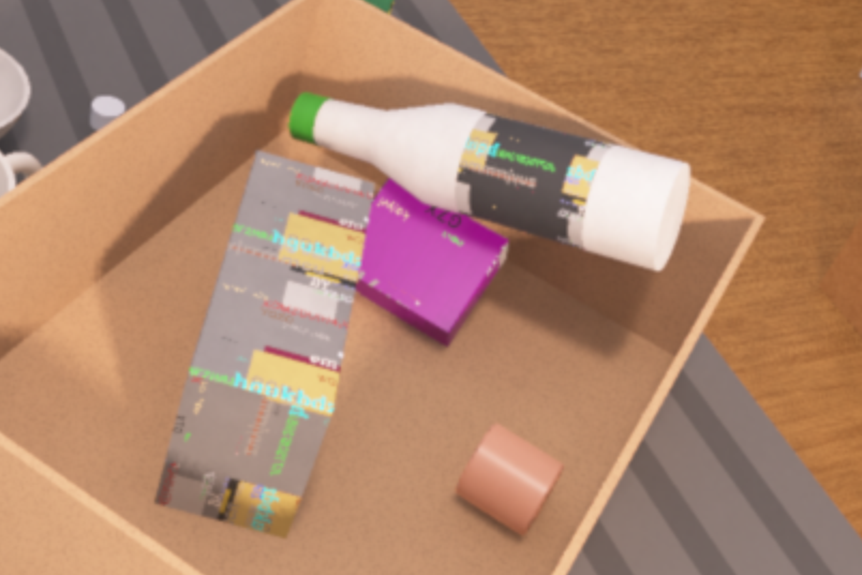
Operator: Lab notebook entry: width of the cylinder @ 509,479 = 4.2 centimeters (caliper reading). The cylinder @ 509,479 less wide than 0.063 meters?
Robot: Yes.
